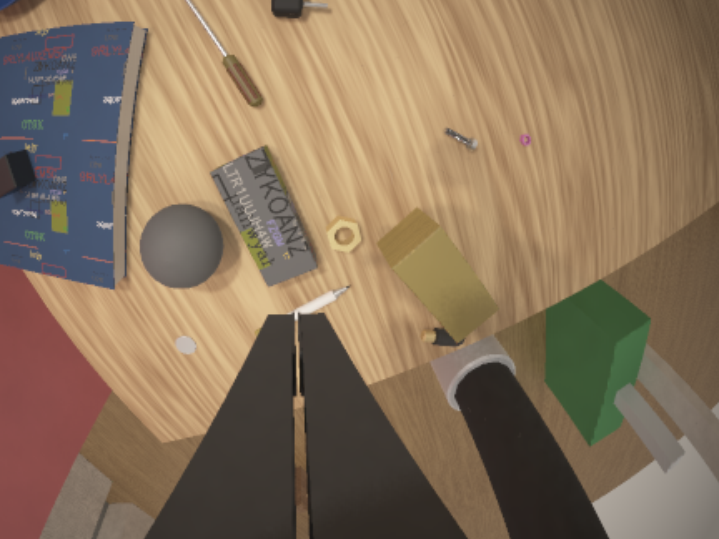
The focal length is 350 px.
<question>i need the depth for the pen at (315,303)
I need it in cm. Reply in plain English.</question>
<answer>The pen at (315,303) is at a depth of 31.1 cm.</answer>
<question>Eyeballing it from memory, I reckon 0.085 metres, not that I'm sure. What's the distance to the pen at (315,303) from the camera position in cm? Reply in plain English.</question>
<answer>Measured from the camera, the pen at (315,303) is 31.1 cm away.</answer>
